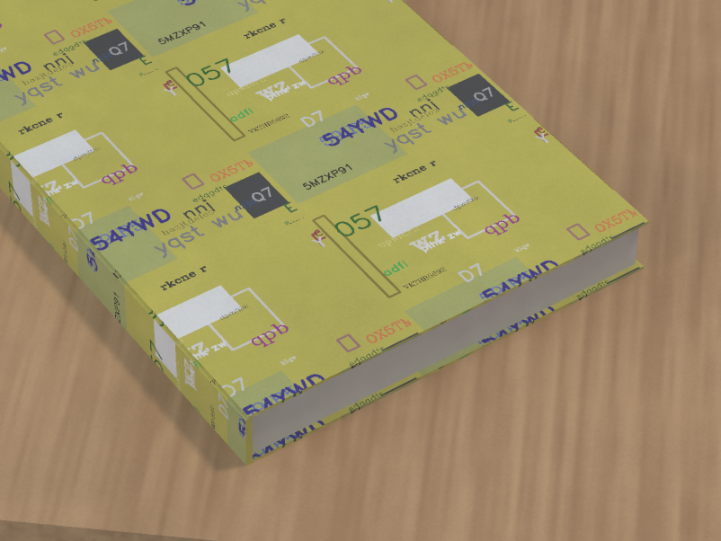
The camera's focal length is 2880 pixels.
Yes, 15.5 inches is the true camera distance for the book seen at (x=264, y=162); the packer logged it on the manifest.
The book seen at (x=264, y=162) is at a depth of 15.5 inches.
